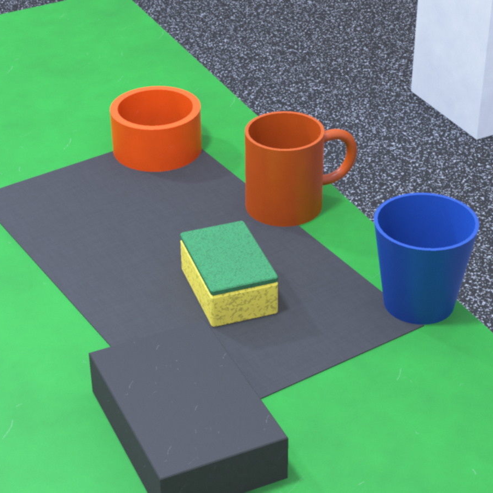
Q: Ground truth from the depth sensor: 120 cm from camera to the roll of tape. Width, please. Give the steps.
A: Distance from the camera ≈ 120.0 cm (as stated)
Opposite edges: (112, 130), (200, 127)
Span in pixels = sqrt((200 - 112)^2 + (130 - 127)^2) = 88 px
Focal length ≈ 1250 px
Physical span = distance from the camera * span in pixels / focal length = 120.0 * 88 / 1250 = 8.4 cm
